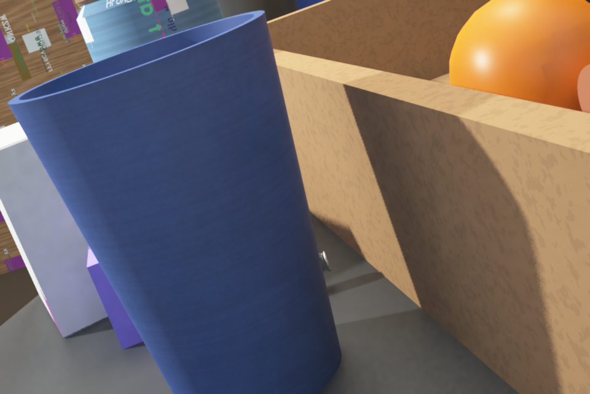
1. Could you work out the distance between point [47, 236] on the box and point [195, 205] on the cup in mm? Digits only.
149
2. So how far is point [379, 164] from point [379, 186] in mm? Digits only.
12
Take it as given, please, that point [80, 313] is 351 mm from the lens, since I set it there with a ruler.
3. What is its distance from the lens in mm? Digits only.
351
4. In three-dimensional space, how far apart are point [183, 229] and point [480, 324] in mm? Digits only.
80
